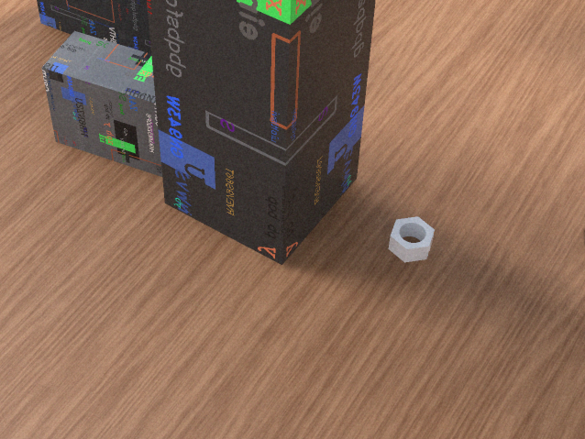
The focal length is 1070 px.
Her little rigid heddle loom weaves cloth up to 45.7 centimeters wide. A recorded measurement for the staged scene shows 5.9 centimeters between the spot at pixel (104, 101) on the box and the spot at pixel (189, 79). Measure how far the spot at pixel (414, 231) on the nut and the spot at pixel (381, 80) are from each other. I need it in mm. 87 mm
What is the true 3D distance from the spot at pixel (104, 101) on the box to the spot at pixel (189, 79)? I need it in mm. 59 mm
